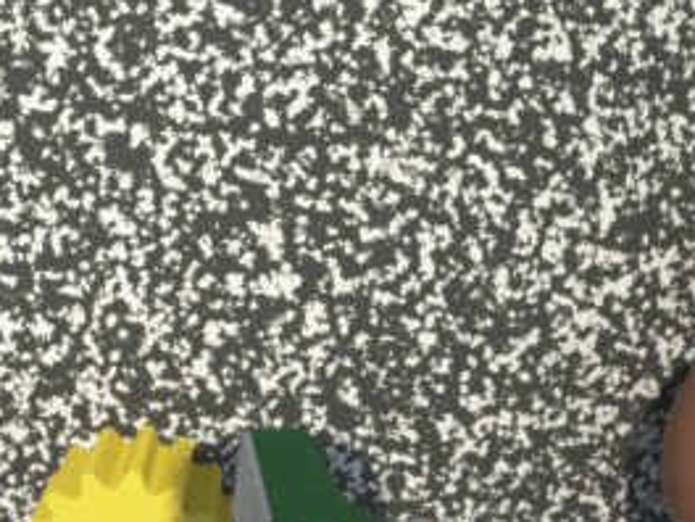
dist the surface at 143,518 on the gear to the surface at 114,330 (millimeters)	41
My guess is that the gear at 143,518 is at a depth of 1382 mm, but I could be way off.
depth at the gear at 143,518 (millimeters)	168
